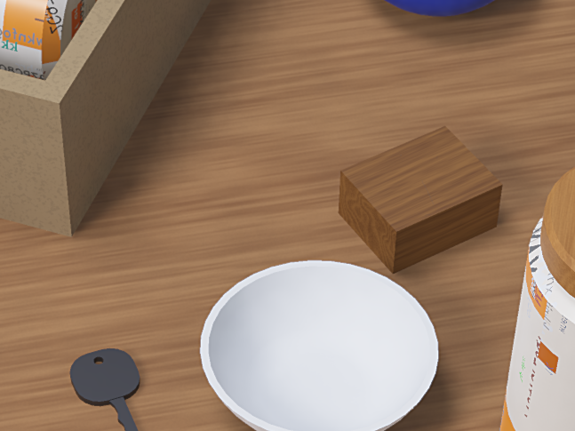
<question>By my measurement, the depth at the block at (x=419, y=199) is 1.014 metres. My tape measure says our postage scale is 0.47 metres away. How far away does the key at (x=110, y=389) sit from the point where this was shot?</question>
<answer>0.963 metres.</answer>
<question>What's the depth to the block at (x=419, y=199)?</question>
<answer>1.014 metres.</answer>
